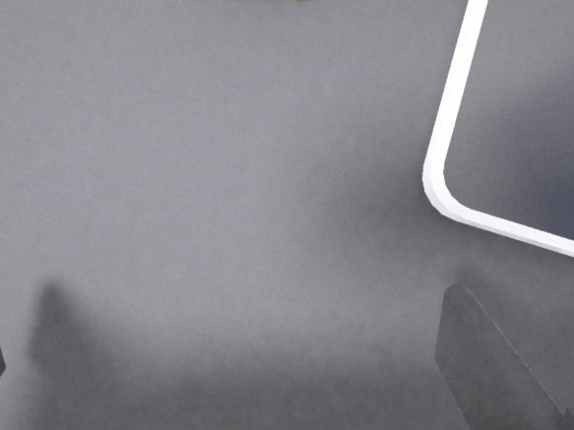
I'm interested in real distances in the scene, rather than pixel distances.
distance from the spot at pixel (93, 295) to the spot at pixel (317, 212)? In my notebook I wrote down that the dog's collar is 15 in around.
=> Approx. 2.1 in.
